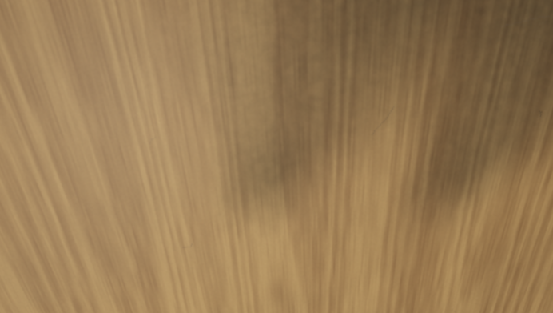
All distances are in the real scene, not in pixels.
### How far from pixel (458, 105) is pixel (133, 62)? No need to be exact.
10 cm.

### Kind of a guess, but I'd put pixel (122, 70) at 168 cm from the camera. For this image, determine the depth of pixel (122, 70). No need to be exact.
11 cm.

